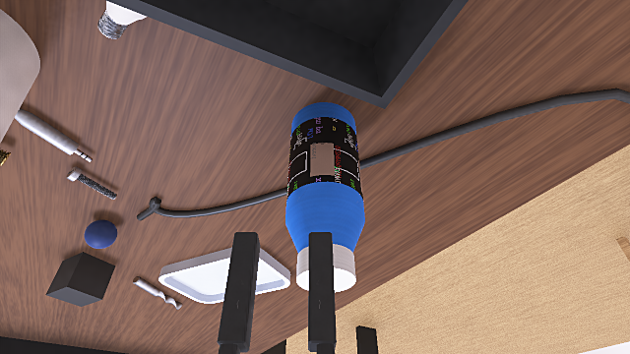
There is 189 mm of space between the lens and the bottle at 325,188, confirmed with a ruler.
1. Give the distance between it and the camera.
189 mm.
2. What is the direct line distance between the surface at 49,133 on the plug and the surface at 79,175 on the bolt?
~44 mm.
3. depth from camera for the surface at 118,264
~411 mm.
